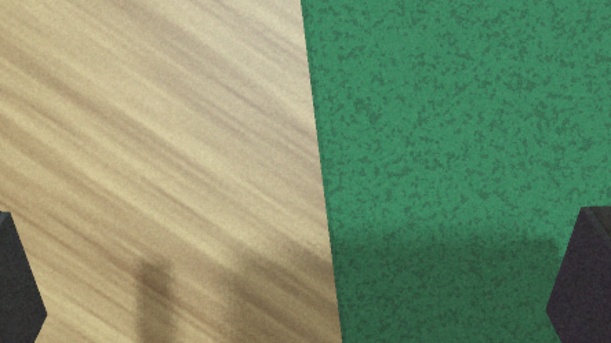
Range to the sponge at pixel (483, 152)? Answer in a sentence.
The camera sees the sponge at pixel (483, 152) at a depth of 113 mm.
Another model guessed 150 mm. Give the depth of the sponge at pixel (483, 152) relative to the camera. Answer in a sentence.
The z-distance from the camera to the sponge at pixel (483, 152) is 113 mm.
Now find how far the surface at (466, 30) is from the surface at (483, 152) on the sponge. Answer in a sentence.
The straight-line distance between the surface at (483, 152) on the sponge and the surface at (466, 30) is 24 mm.
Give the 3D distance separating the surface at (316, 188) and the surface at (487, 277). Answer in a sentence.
The surface at (316, 188) and the surface at (487, 277) are 51 mm apart.
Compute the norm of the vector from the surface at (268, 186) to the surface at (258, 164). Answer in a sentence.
Going straight from the surface at (268, 186) to the surface at (258, 164) covers 6 mm.
